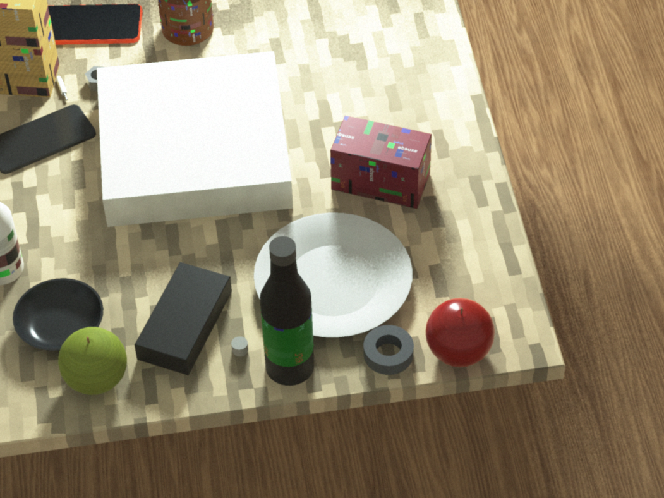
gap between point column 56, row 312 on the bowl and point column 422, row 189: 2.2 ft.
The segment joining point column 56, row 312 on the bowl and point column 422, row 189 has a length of 2.2 ft.
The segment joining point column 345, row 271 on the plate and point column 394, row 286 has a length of 0.3 ft.
